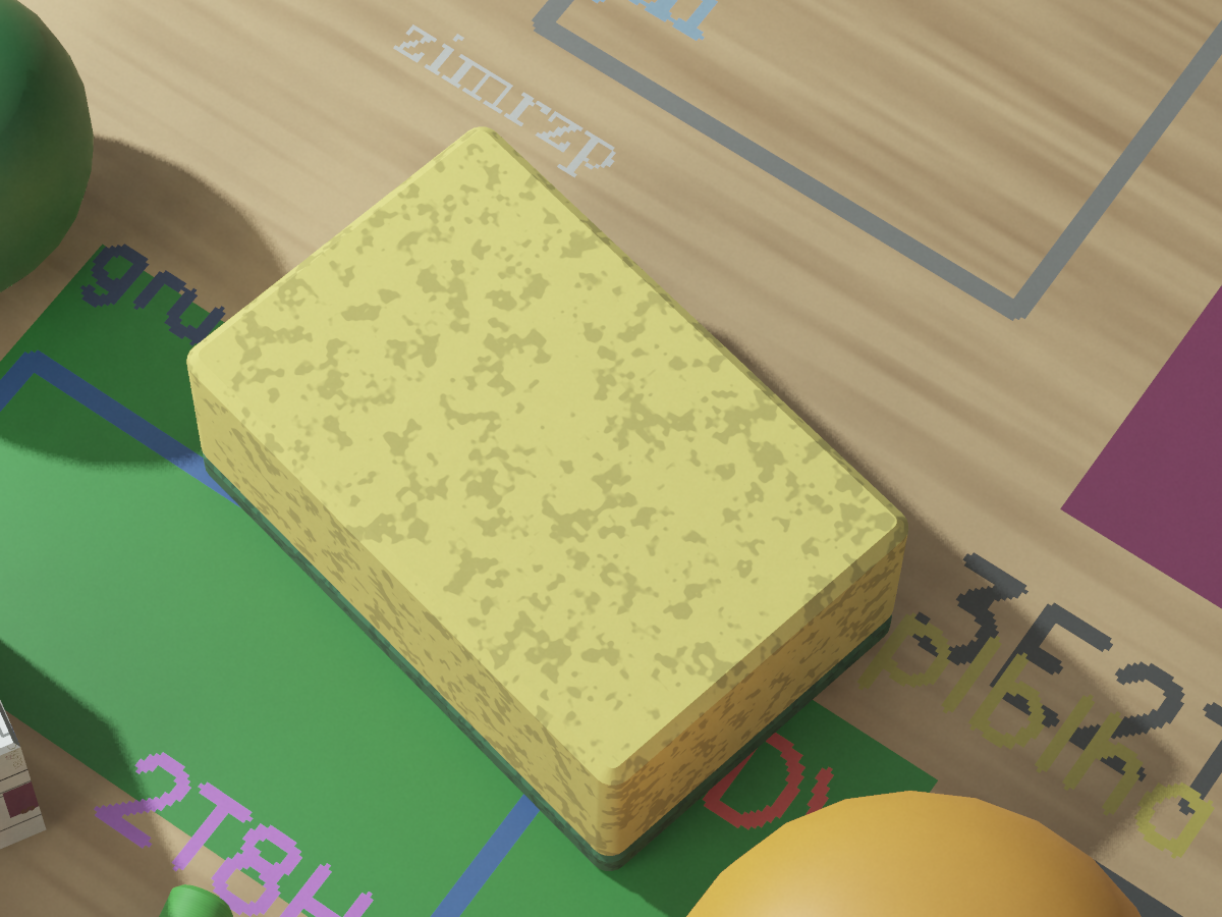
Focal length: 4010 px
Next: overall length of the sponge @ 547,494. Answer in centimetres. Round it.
11
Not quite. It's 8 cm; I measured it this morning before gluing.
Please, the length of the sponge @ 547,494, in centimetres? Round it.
8
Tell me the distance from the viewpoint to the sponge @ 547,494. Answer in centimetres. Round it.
47
